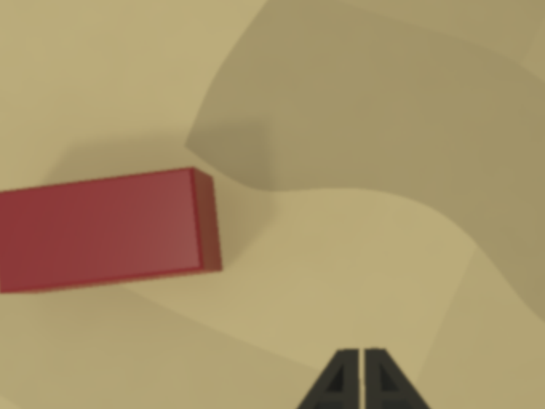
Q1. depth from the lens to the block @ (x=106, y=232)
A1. Estimated at 26 centimeters.

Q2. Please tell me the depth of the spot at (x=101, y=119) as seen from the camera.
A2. Close to 29 centimeters.

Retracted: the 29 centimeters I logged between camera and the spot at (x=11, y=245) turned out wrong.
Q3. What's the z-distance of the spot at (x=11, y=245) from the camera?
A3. Roughly 27 centimeters.

